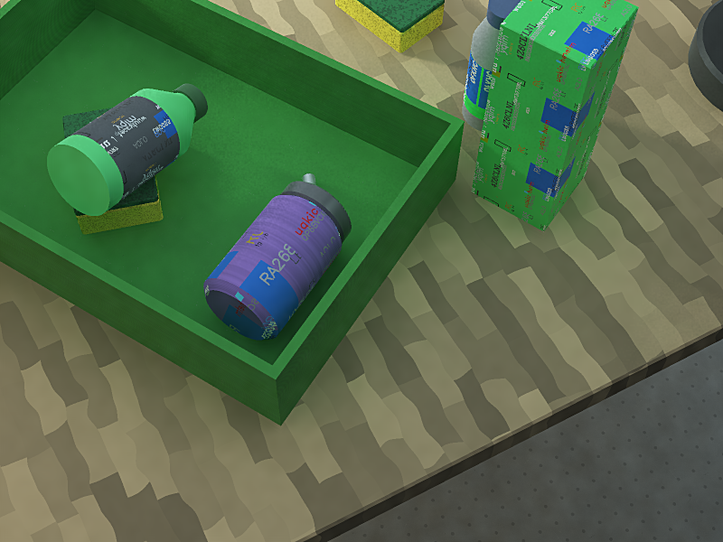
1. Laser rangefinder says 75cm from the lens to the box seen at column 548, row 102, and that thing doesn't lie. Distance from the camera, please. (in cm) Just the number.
75
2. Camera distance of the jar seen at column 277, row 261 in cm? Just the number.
76.7
